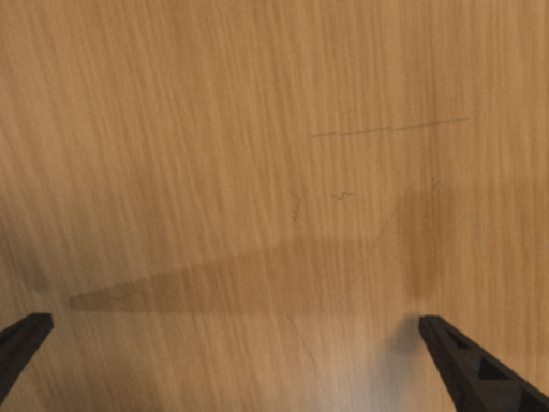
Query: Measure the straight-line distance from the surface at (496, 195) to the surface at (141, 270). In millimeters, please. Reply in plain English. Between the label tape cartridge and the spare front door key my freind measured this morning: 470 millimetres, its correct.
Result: Straight-line distance, the surface at (496, 195) to the surface at (141, 270): 108 mm.
